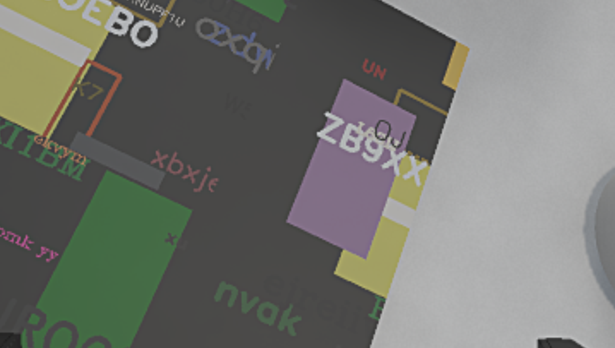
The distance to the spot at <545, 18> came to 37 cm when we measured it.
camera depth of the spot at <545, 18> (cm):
37
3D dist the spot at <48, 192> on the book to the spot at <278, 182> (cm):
7
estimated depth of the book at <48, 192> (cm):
26.8
